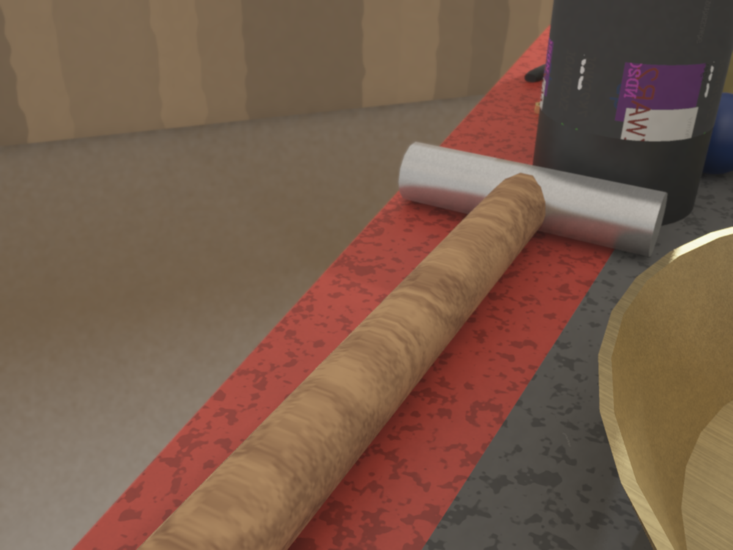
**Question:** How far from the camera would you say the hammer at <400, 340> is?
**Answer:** roughly 22.7 centimetres

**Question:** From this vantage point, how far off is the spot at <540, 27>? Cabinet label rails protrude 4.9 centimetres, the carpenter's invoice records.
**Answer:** roughly 355.9 centimetres

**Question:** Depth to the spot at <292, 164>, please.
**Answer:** roughly 286.3 centimetres

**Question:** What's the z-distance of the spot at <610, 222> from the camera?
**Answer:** roughly 31.3 centimetres

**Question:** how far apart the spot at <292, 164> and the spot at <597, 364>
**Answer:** roughly 266.2 centimetres

